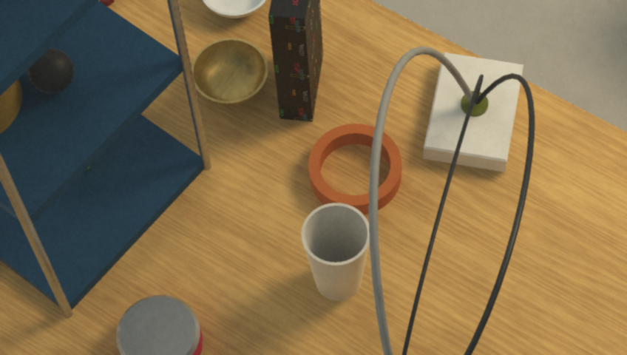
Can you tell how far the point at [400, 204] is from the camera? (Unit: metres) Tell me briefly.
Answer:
The camera is separated from the point at [400, 204] by 1.6 metres.
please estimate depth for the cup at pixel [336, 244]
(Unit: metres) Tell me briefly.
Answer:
The cup at pixel [336, 244] has a depth from the camera of 1.5 metres.
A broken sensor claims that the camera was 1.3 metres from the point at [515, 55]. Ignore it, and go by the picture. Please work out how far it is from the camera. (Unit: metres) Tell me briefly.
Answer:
Along the camera's viewing axis, the point at [515, 55] is 2.8 metres out.
